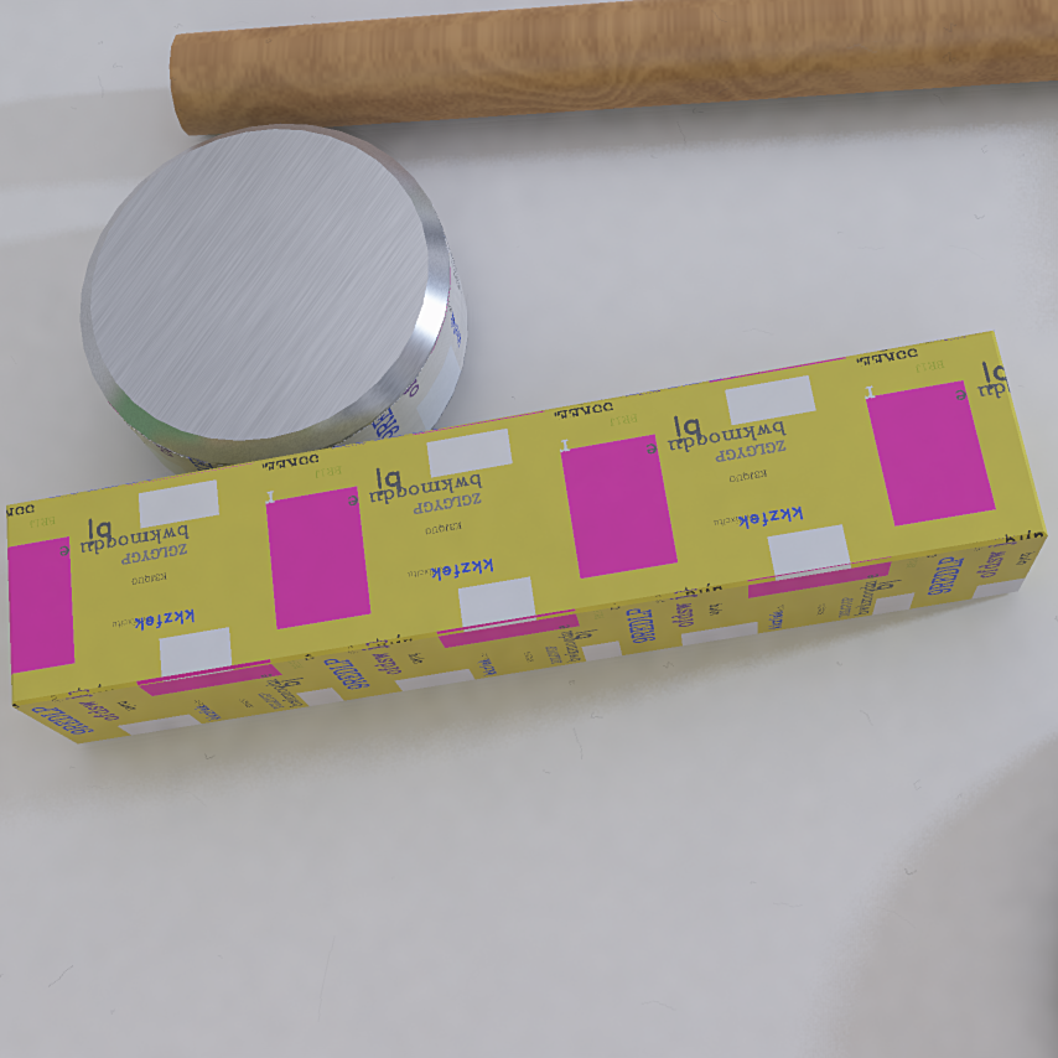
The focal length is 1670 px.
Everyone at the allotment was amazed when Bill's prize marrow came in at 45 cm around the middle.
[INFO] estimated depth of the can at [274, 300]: 36.6 cm
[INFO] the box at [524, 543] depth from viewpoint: 33.6 cm
